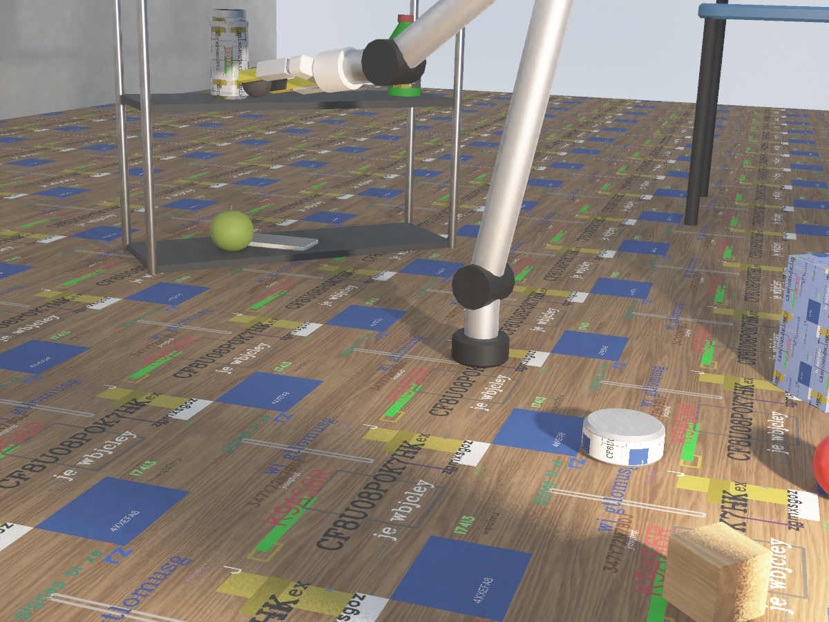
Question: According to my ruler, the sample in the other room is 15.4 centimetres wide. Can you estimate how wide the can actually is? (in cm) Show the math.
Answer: Distance from the camera: about 111.5 cm
Edge pixels: (582, 434), (663, 442)
Apparent size = sqrt((663 - 582)^2 + (442 - 434)^2) = 81 px
Focal length: about 1080 px
Real size = distance from the camera * apparent size / focal length = 111.5 * 81 / 1080 = 8.4 cm
